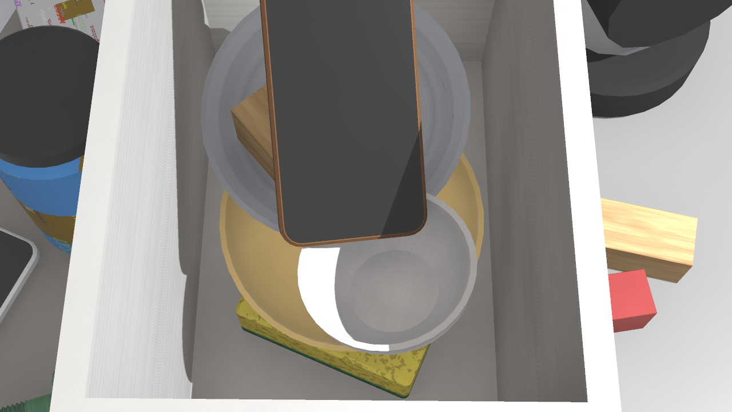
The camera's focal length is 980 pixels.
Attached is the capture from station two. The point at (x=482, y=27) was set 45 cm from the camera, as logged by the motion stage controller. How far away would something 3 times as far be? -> 135 cm
